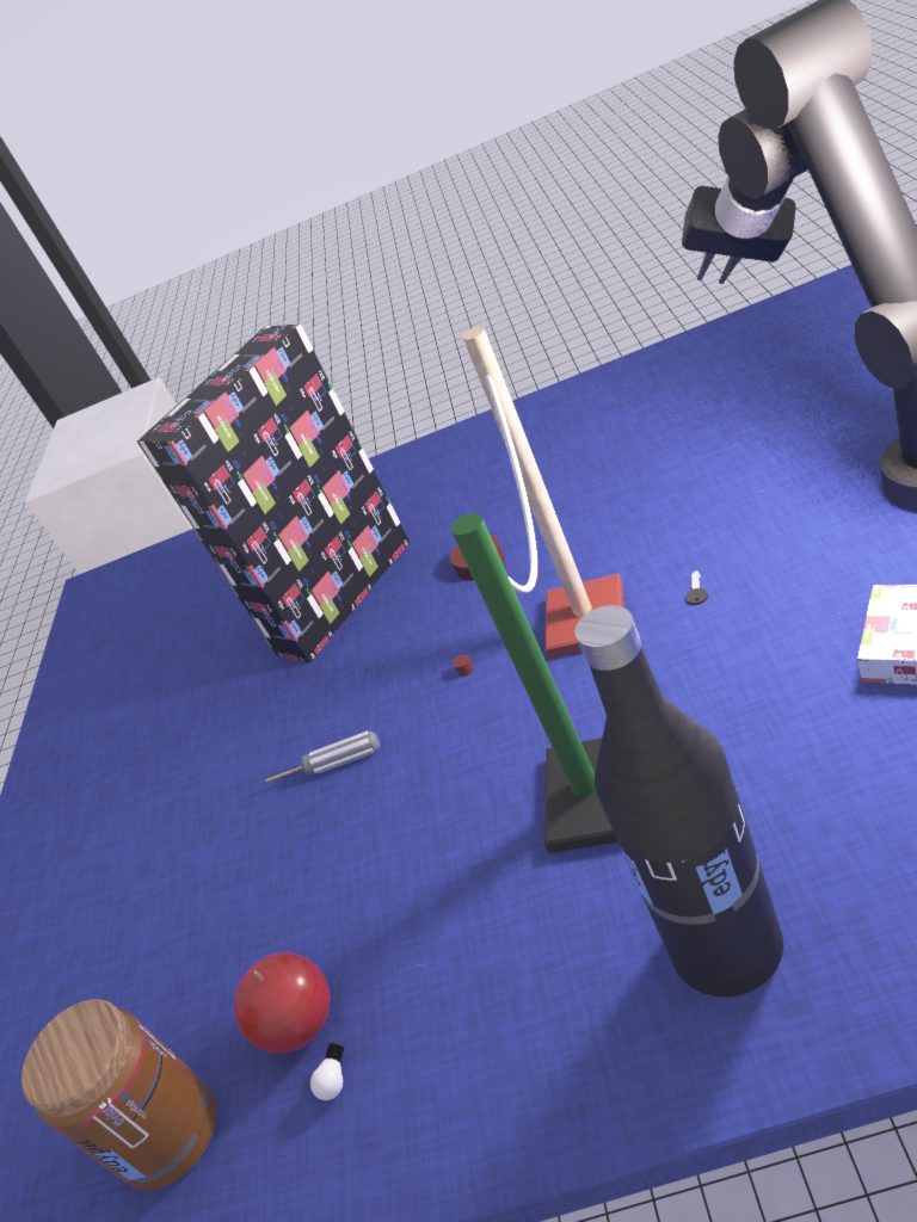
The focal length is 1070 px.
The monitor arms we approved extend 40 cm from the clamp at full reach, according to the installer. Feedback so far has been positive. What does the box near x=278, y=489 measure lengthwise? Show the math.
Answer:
Depth: about 110.1 cm
Edge pixels: (212, 373), (360, 600)
Span in pixels = sqrt((360 - 212)^2 + (600 - 373)^2) = 271 px
Actual span = depth * span in pixels / focal length = 110.1 * 271 / 1070 = 27.9 cm
